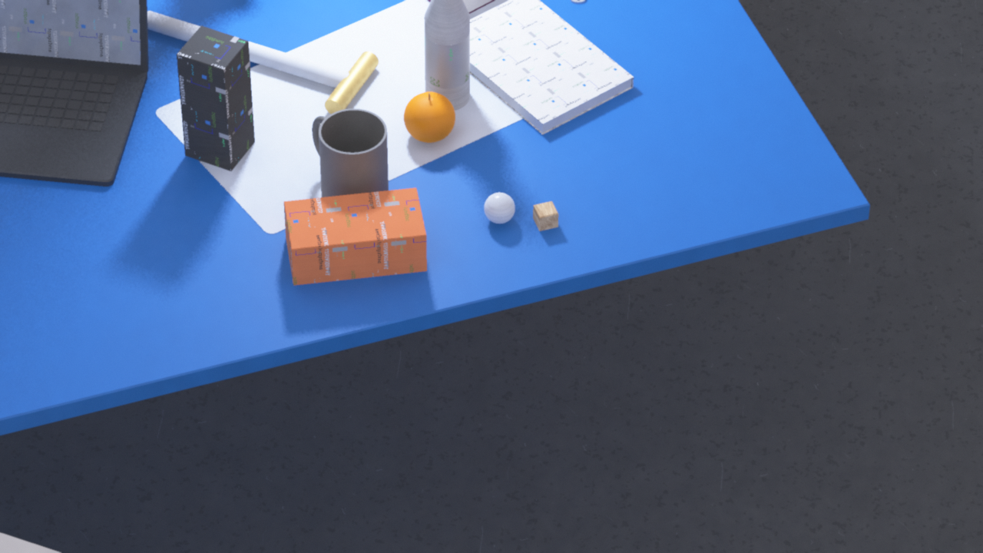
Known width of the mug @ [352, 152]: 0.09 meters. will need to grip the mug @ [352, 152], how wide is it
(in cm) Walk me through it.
True size ≈ 9.0 cm, as given
So the width is 9.0 cm.
